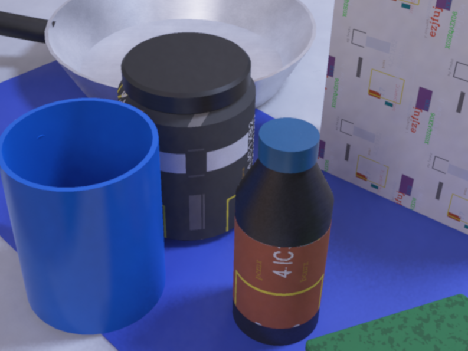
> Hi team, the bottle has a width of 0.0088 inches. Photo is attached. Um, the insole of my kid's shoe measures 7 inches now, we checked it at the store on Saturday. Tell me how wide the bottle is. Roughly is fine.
That 0.0088 inches doesn't fit this picture. I'd estimate 2 inches.
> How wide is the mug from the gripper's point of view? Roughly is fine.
3 inches
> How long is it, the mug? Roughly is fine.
5 inches
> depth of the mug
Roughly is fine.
15 inches
